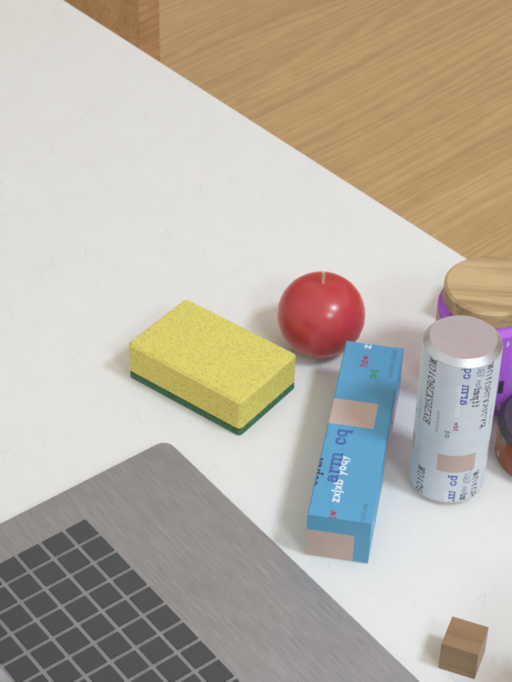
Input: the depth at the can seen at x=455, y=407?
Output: about 117.9 cm
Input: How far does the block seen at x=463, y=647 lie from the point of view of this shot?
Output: about 111.3 cm
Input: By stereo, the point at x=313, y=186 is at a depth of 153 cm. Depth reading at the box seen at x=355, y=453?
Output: about 122.1 cm
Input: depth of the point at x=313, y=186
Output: 153 cm
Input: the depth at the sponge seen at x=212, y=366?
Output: about 129.7 cm
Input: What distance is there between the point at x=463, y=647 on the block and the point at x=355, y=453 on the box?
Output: about 17 cm
